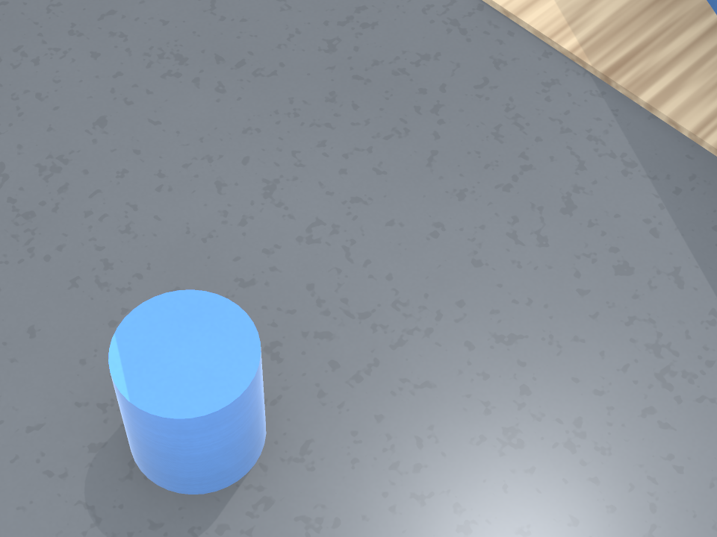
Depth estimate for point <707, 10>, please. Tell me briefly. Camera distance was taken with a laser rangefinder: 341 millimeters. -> Along the camera's viewing axis, point <707, 10> is 341 millimeters out.
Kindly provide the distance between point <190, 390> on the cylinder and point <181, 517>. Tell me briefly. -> Straight-line distance, point <190, 390> on the cylinder to point <181, 517>: 35 millimeters.
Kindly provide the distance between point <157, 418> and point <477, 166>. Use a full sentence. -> Measured point to point, point <157, 418> and point <477, 166> are 118 millimeters apart.
